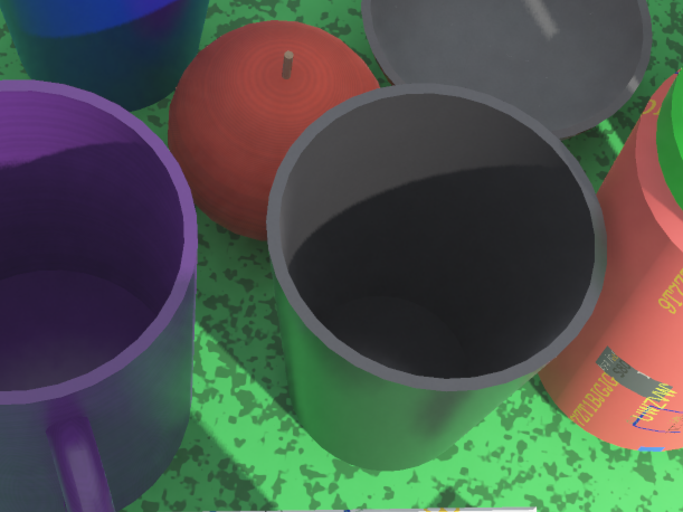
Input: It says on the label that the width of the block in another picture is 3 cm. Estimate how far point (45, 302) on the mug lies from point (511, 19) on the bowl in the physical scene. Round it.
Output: 18 cm.
